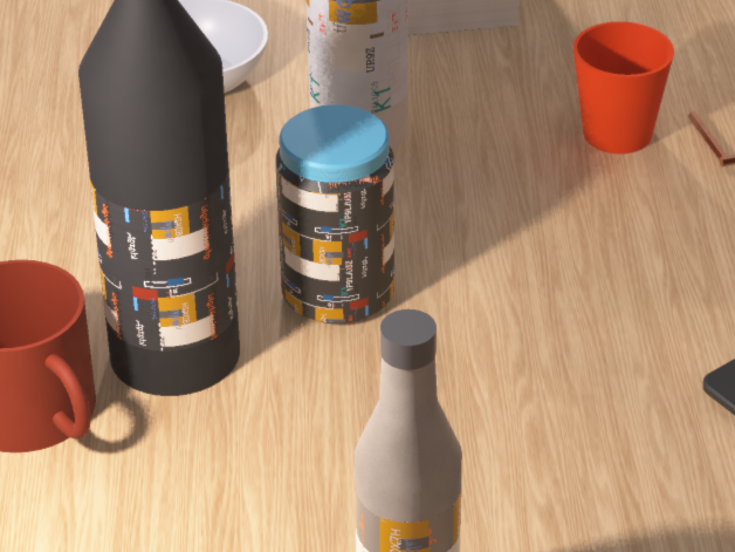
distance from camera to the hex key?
approximately 66.2 in
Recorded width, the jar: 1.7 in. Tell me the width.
1.7 in
